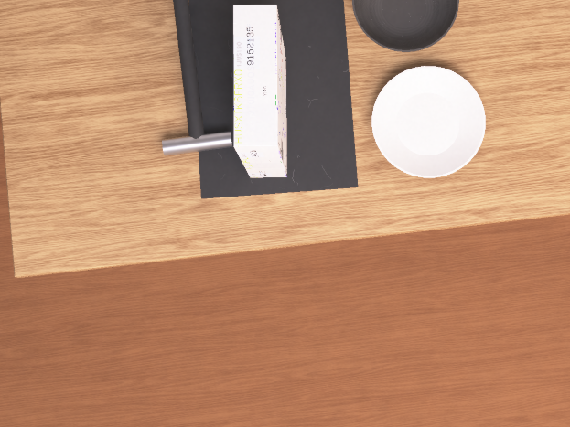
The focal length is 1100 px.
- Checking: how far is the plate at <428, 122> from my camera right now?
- Roughly 1.77 m
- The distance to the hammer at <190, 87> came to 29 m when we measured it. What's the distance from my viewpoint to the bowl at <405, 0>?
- Roughly 1.79 m
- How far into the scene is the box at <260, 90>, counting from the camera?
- Roughly 1.49 m
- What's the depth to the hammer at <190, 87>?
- 29 m can't be right. It looks like about 1.77 m.
